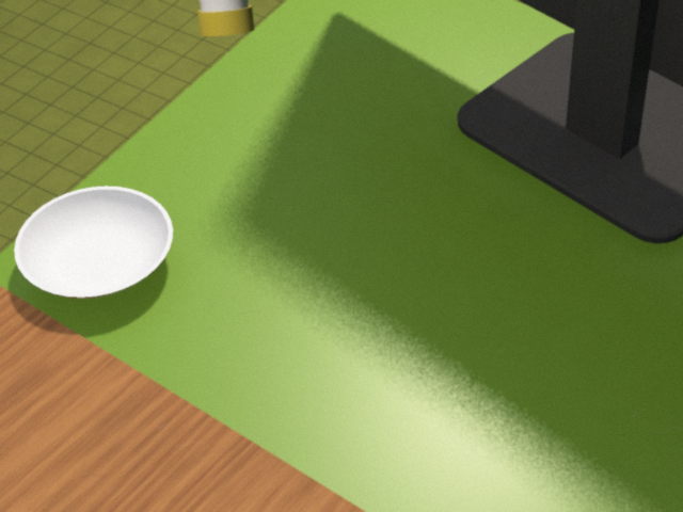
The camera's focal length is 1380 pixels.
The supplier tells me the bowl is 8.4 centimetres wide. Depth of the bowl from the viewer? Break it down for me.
Actual size = 8.4 cm (as stated)
Opposite edges: (16, 242), (170, 242)
Size in the image = 170 - 16 = 154 px
Distance from the camera = focal length * actual size / size in the image = 1380 * 8.4 / 154 = 75.3 cm
